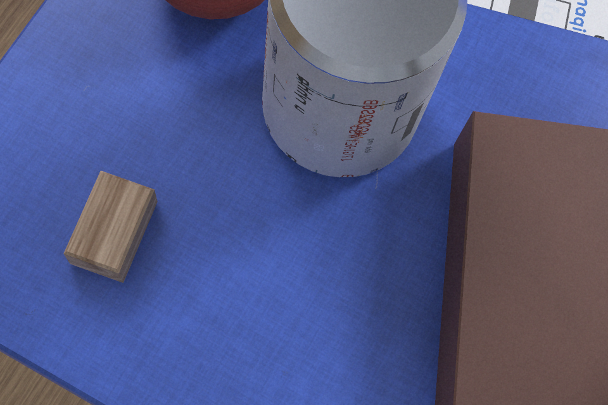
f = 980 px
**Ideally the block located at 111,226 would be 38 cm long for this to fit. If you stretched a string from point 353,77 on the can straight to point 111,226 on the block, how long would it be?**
13.2 cm

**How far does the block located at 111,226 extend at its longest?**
4.2 cm

